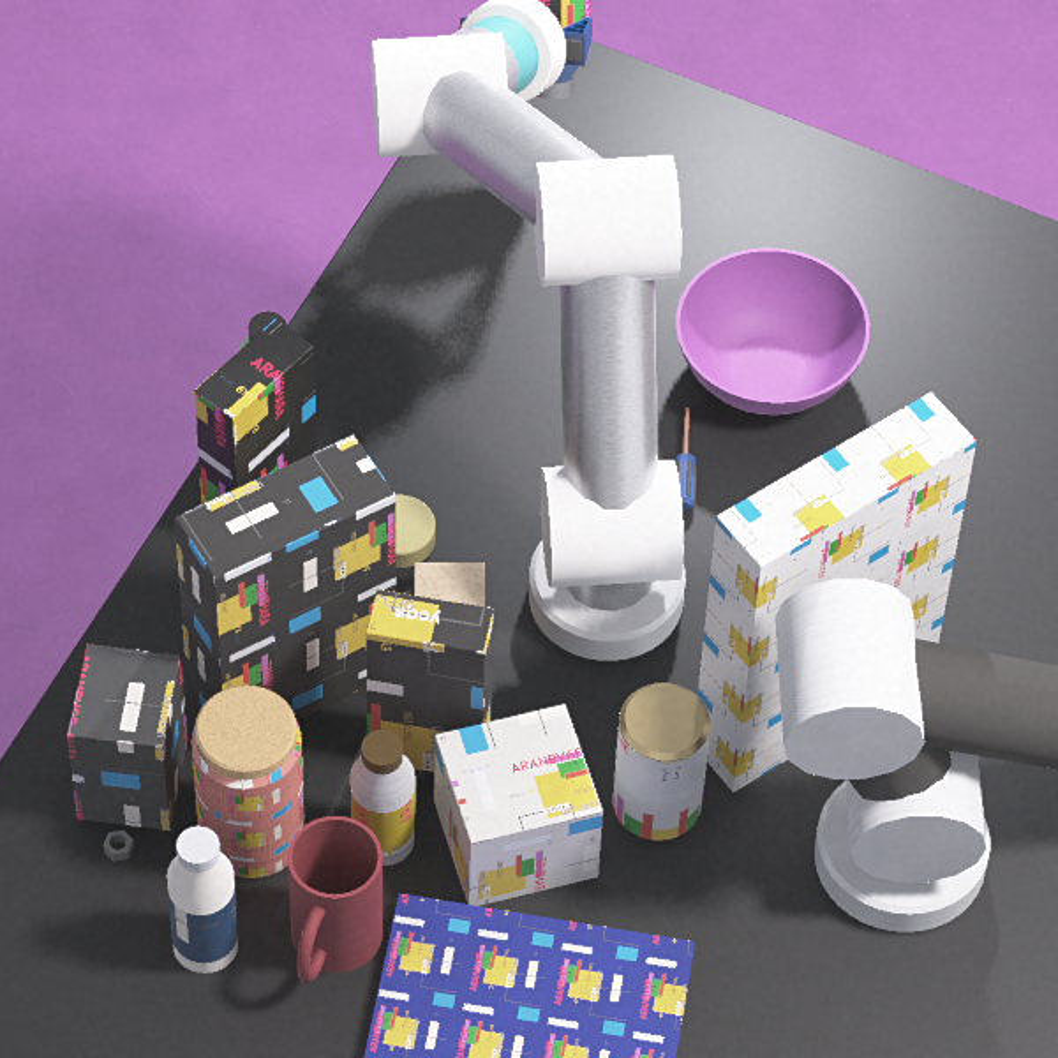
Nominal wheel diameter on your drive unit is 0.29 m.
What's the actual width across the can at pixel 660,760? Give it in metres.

approx. 0.07 m

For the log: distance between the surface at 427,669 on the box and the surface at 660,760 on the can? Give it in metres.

approx. 0.18 m

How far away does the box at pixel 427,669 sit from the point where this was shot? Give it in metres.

approx. 3.14 m

